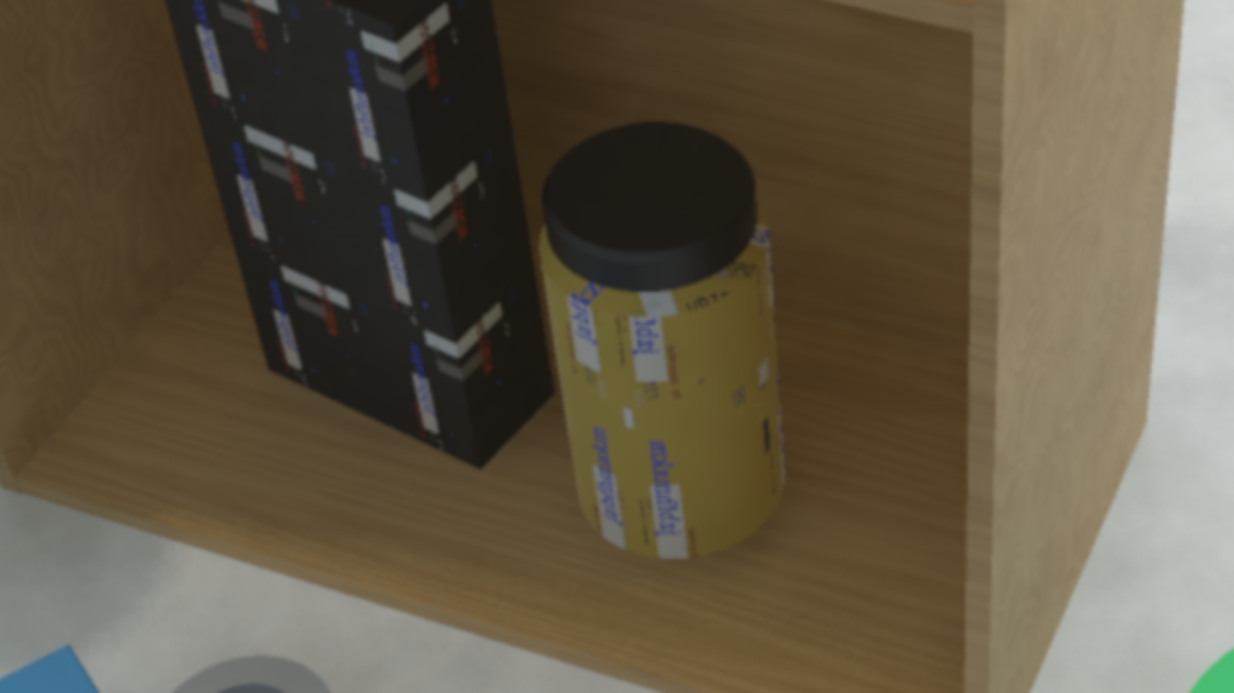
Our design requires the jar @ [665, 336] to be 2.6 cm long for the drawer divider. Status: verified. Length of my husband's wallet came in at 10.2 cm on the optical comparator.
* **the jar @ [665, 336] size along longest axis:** 13.6 cm.
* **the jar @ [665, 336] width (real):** 6.3 cm.
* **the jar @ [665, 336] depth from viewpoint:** 67.2 cm.
